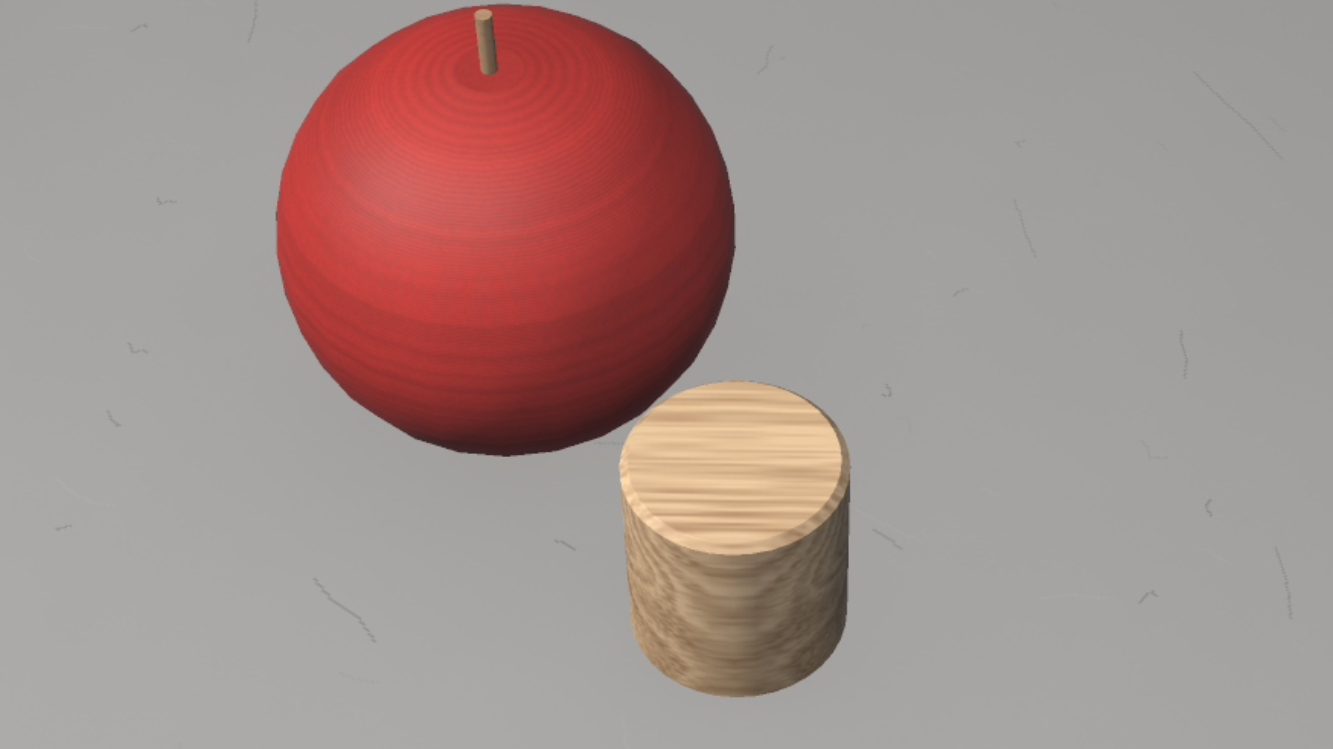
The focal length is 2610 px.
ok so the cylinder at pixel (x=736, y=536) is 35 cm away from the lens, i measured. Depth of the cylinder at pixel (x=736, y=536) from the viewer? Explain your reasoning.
Distance = 35.0 cm (as stated)
So the depth is 35.0 cm.
